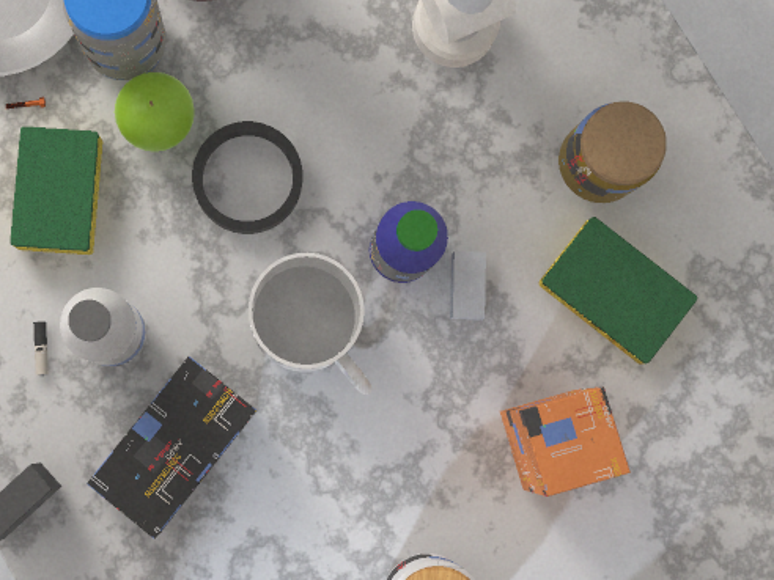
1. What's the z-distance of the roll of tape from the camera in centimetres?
135.3
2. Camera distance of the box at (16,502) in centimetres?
127.5
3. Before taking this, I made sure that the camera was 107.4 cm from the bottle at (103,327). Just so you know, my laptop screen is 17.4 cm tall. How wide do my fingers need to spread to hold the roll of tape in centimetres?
8.2
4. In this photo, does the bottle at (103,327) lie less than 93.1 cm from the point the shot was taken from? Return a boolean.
false
